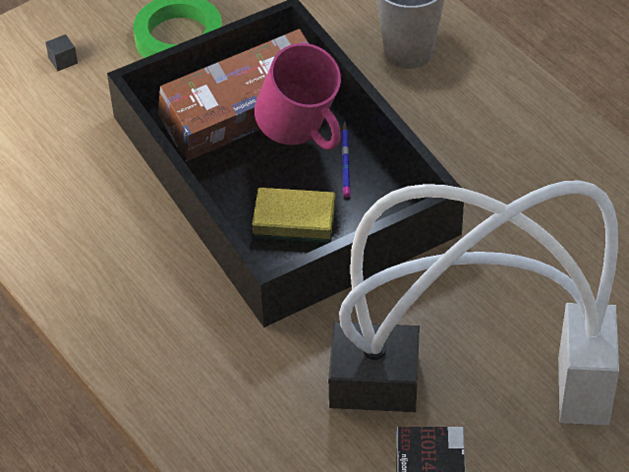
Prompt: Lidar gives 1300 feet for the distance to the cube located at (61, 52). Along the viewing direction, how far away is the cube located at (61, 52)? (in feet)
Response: About 7 feet, going by the photo. Is 1300 feet a typo?

